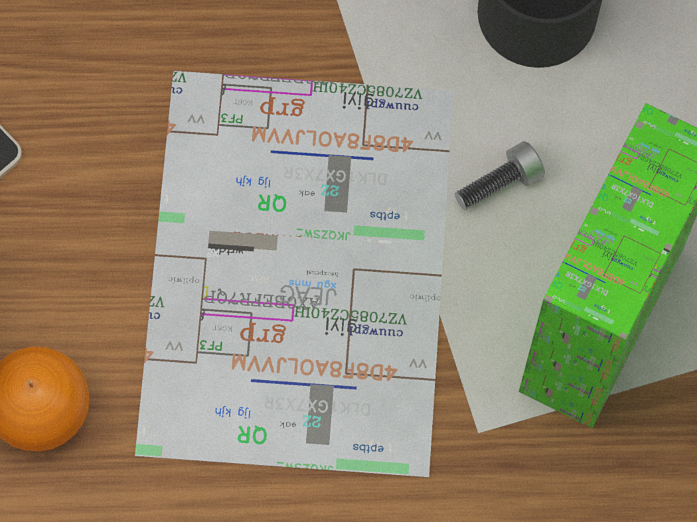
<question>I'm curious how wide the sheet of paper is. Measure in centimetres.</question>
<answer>21</answer>
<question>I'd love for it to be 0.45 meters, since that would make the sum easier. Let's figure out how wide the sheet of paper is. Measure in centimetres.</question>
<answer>21</answer>
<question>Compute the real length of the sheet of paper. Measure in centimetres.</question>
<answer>30</answer>
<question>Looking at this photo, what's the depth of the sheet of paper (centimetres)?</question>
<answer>194</answer>
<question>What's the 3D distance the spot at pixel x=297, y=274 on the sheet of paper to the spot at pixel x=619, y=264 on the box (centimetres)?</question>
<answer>31</answer>
